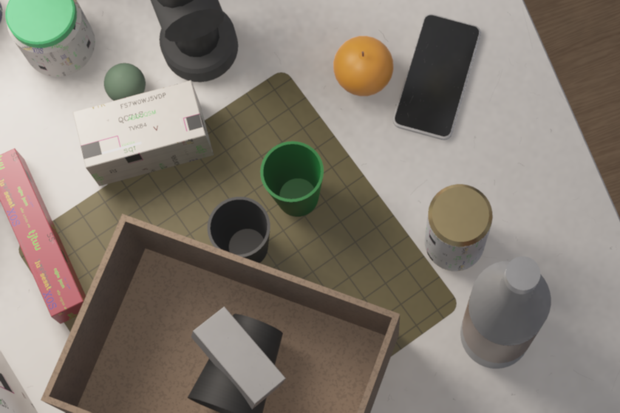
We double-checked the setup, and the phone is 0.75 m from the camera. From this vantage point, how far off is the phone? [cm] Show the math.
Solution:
Distance from the camera = 75.0 cm (your figure)
Answer: 75.0 cm
